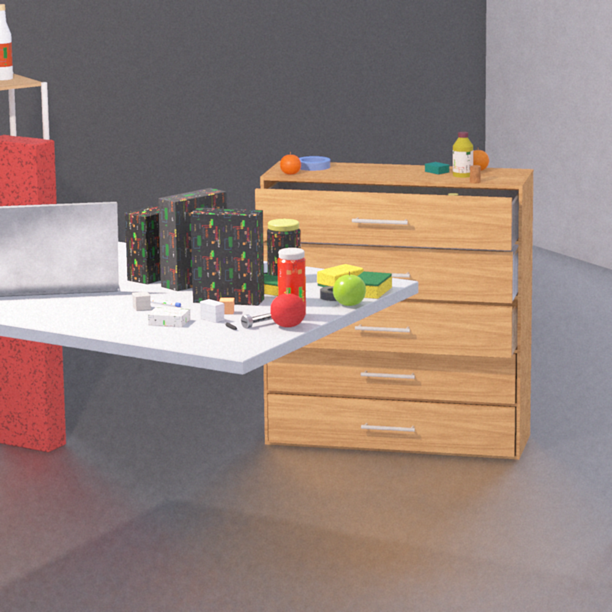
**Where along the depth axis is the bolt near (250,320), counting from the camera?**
About 5.32 m

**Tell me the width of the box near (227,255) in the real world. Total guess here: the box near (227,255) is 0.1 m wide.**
About 0.17 m

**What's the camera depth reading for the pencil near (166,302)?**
About 5.53 m

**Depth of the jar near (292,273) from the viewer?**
About 5.37 m

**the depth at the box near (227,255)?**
About 5.51 m

